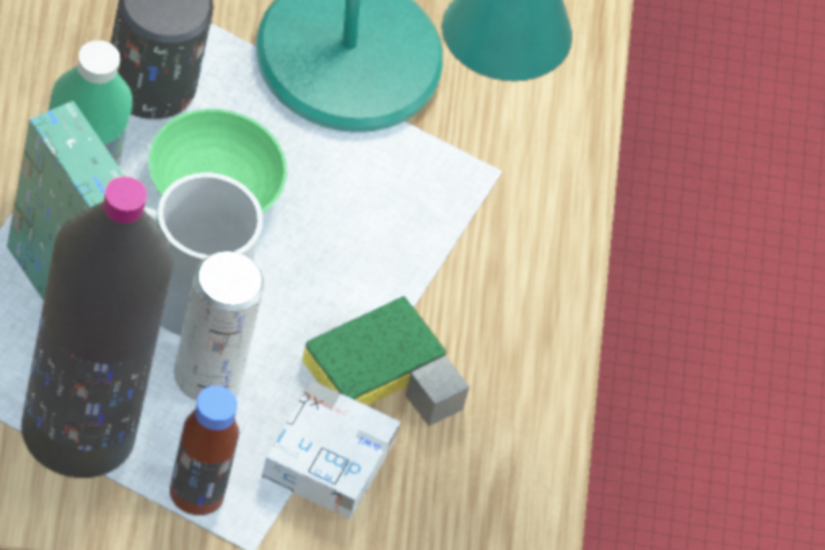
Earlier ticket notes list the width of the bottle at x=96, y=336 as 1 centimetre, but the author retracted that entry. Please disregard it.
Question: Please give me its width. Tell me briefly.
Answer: I'd put it at 9 centimetres.

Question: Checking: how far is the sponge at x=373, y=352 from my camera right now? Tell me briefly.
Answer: Its depth is about 514 centimetres.

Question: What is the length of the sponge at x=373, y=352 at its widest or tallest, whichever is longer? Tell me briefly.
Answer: About 10 centimetres, I think.

